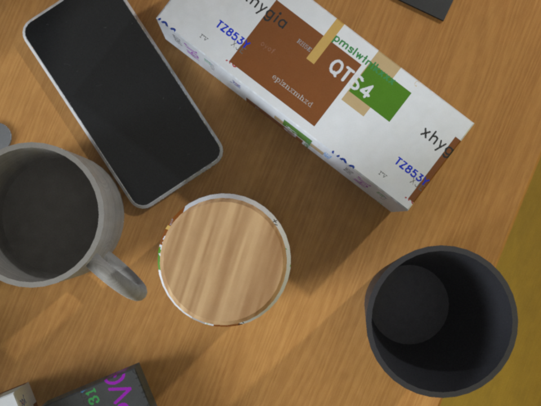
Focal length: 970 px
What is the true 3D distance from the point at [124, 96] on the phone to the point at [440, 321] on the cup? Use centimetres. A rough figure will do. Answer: Around 25 centimeters.
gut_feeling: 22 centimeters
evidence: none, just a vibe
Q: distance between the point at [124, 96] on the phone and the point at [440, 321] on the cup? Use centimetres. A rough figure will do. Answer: Around 25 centimeters.
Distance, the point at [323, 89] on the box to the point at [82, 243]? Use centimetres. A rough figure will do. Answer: Around 19 centimeters.
